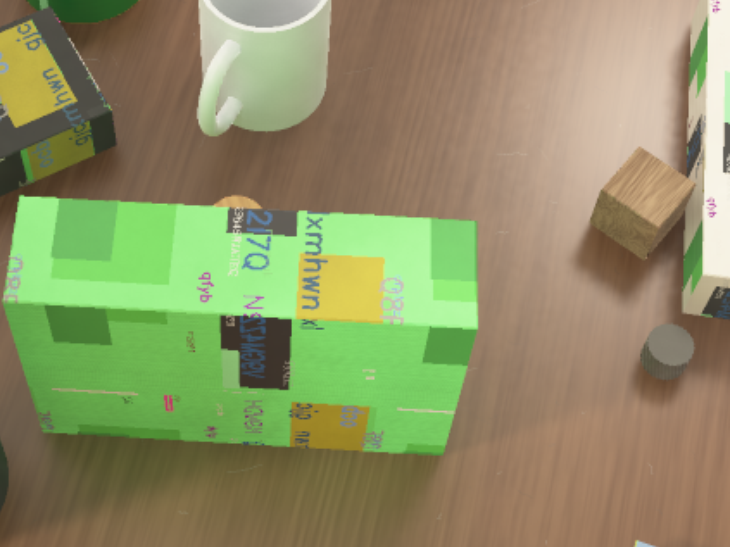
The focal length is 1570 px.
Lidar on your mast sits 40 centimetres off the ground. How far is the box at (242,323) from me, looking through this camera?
I'd say 70.2 centimetres.

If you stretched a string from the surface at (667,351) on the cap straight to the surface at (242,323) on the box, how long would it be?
Roughly 26.1 centimetres.

